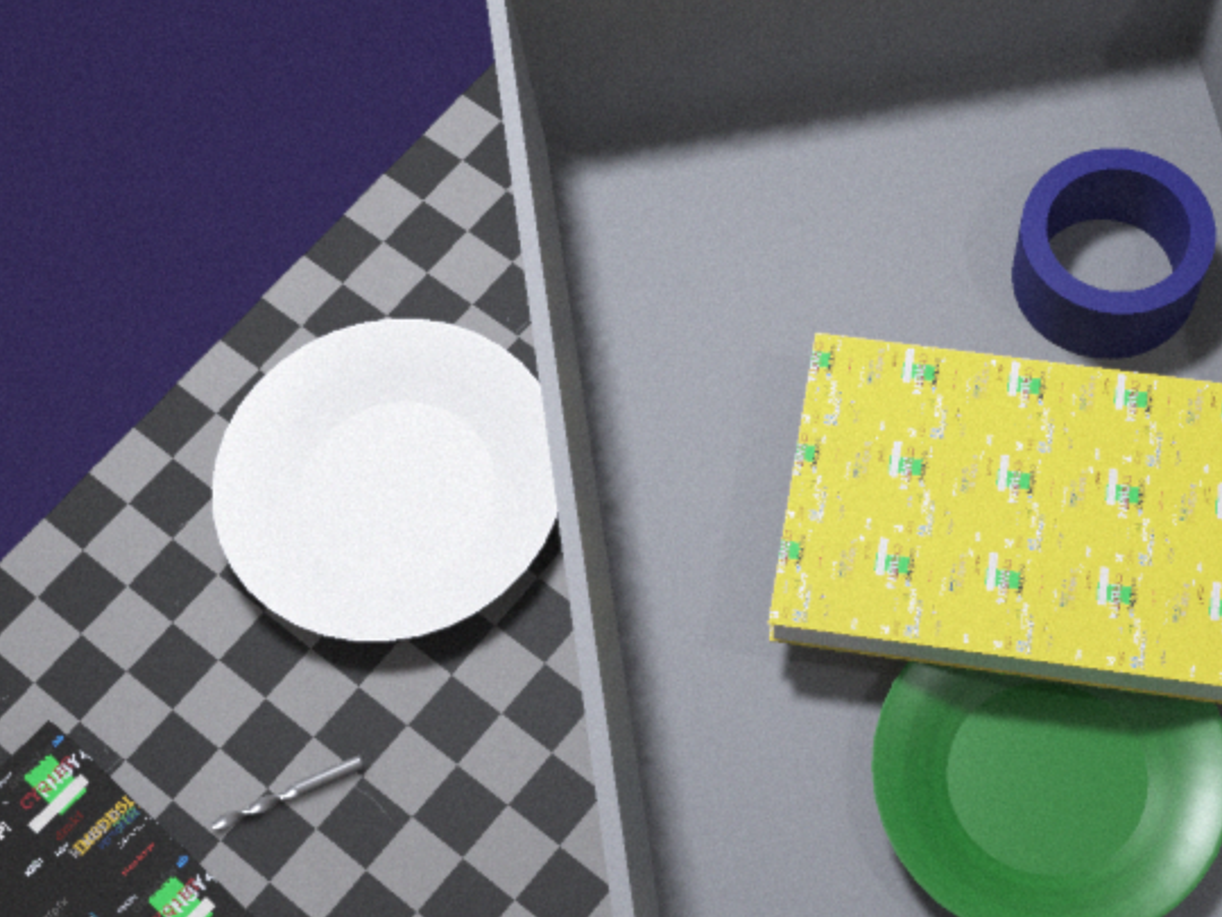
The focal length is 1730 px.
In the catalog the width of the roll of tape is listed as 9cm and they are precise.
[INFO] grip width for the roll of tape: 9cm
